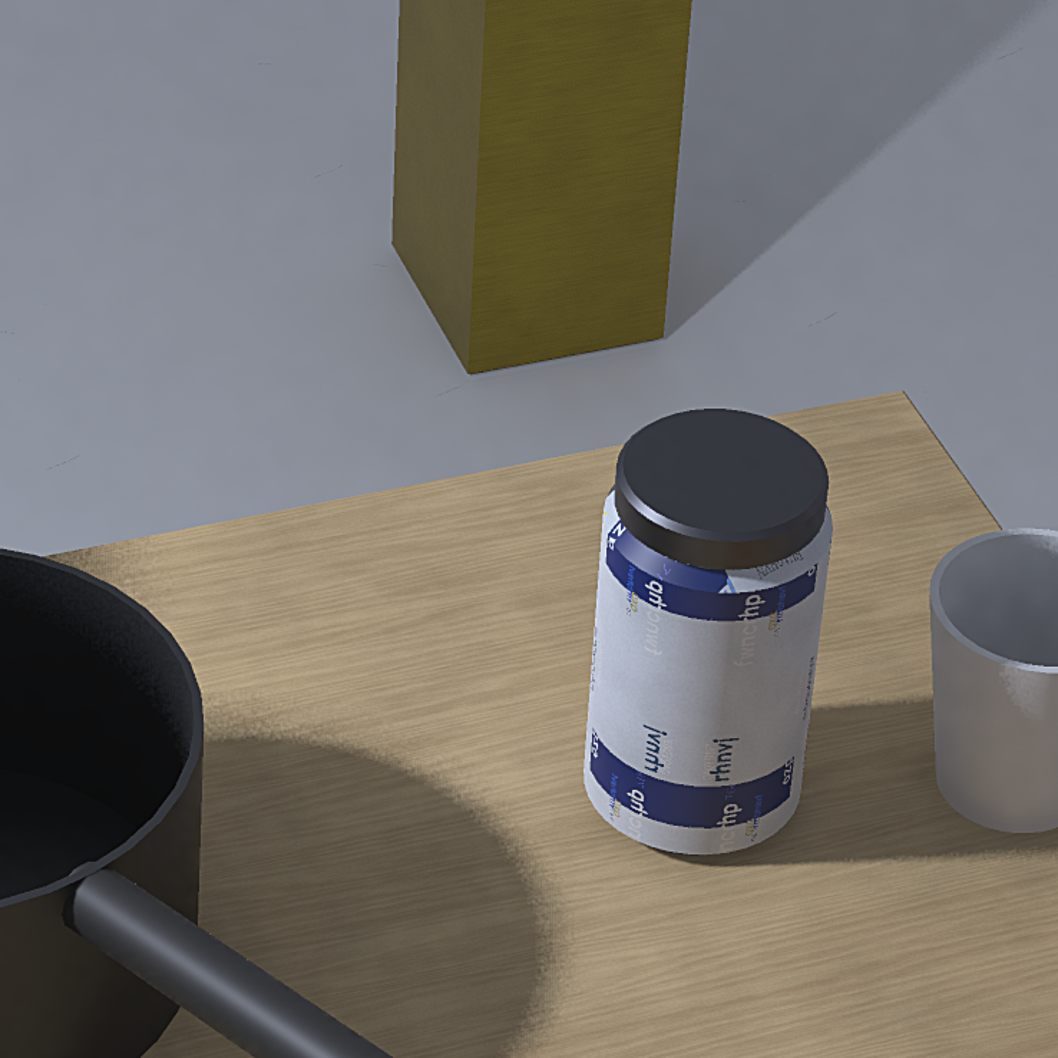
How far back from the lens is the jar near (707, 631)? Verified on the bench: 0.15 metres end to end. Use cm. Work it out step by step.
Real size = 15.0 cm, as given
Edges: (677, 851), (731, 410)
Size in the image = √((731 - 677)² + (851 - 410)²) = 444 px
Focal length ≈ 4110 px
Distance = focal length × real size / size in the image = 4110 × 15.0 / 444 = 138.9 cm
